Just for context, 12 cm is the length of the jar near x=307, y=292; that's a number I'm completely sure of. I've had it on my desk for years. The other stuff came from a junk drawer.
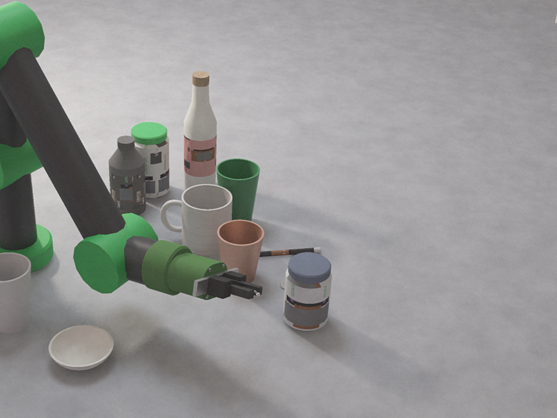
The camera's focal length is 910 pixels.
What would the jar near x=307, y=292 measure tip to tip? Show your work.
True span = 12.0 cm (given)
There's nothing to calculate: the length is 12.0 cm.
